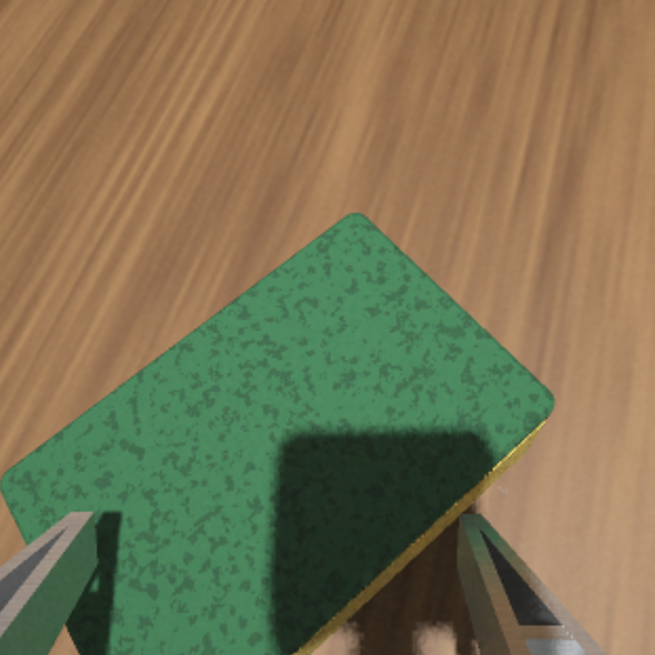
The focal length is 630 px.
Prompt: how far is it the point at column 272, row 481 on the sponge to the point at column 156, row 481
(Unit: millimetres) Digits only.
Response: 23

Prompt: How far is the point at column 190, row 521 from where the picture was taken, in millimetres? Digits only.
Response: 122

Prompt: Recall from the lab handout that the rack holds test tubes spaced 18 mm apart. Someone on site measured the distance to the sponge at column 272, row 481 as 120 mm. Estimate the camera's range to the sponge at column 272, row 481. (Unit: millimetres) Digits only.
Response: 120

